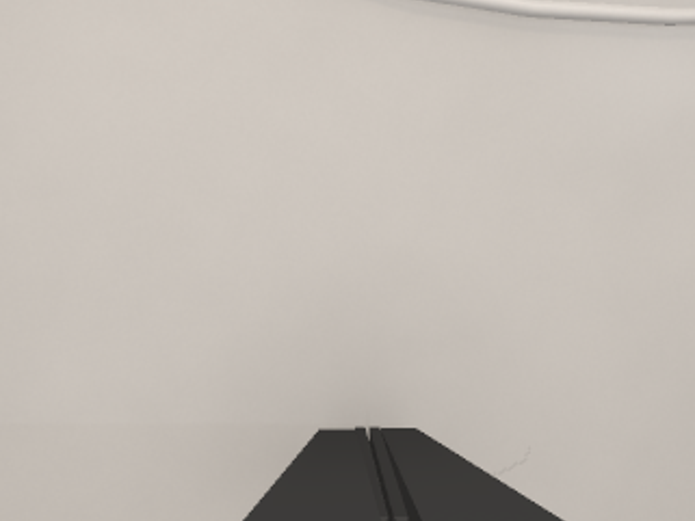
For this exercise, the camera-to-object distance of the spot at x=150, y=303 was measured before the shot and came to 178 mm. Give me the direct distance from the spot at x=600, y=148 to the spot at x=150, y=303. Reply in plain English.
The segment joining the spot at x=600, y=148 and the spot at x=150, y=303 has a length of 126 mm.
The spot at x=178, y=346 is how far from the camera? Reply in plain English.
The camera is separated from the spot at x=178, y=346 by 181 mm.
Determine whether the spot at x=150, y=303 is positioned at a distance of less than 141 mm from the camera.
Nope.
